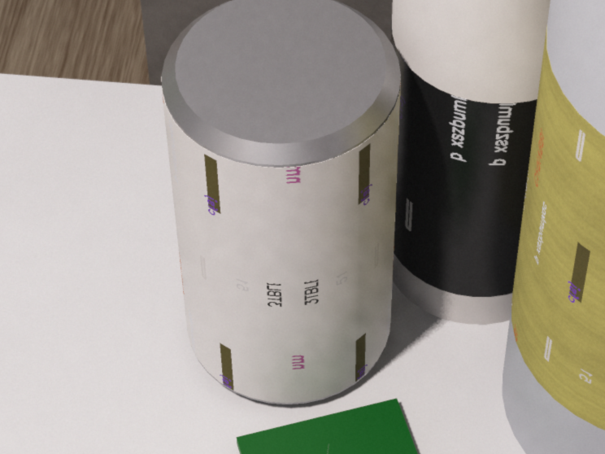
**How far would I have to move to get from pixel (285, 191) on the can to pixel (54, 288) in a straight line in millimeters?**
142

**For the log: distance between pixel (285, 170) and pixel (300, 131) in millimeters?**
11

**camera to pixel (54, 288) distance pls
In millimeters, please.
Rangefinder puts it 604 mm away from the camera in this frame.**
604

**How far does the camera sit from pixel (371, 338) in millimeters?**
563

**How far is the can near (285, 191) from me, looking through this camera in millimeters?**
489

